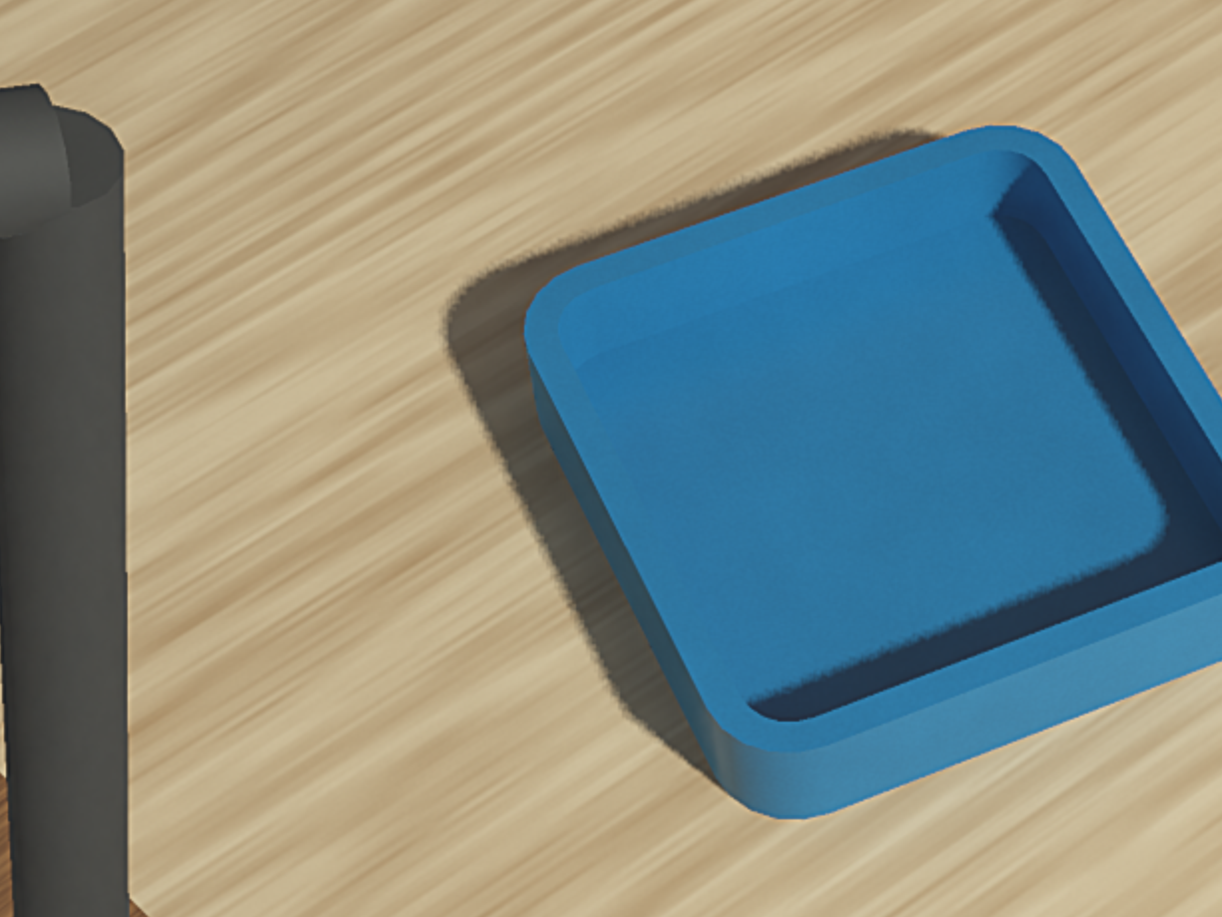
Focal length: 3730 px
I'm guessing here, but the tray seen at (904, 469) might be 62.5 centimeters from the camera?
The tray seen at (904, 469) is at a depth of 66.3 centimeters.
